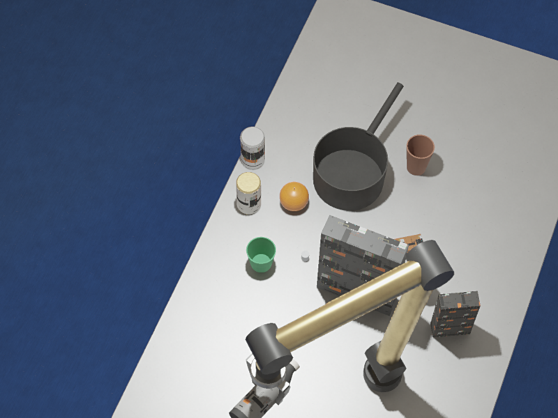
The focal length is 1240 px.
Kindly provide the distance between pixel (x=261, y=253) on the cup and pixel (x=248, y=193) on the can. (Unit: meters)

It's about 0.17 metres.

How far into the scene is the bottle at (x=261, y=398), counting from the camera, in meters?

Looks like 2.8 metres.

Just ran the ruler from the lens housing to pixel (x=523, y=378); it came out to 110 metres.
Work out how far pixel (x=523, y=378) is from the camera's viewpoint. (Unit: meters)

Roughly 4.1 metres. The 110 metres figure must have the wrong number or unit.

